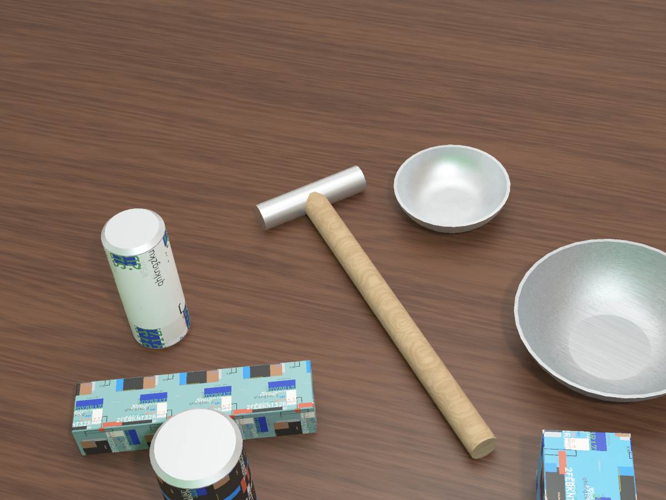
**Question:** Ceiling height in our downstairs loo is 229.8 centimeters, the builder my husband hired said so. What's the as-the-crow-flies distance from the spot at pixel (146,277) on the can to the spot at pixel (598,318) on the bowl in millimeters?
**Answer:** 396

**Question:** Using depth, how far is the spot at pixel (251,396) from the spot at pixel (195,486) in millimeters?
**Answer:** 153

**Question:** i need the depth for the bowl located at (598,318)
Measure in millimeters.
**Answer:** 957

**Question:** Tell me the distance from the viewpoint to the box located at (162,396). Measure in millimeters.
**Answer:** 892

